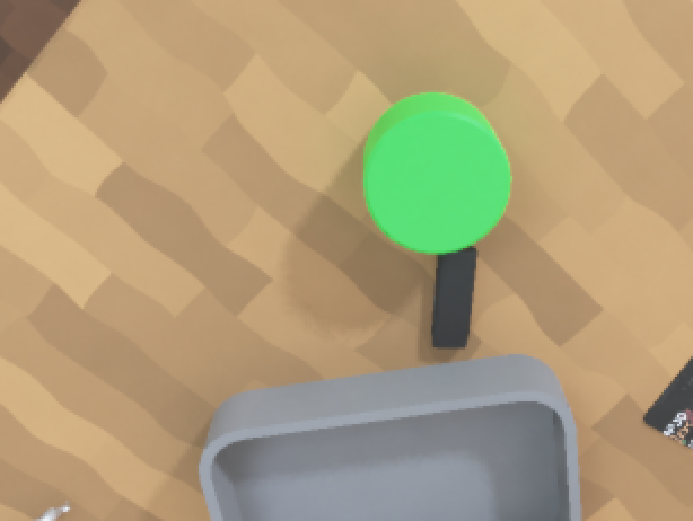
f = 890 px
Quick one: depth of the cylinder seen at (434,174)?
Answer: 0.289m
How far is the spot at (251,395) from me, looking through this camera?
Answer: 0.351m
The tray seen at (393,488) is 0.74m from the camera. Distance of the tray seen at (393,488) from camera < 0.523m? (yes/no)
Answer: No
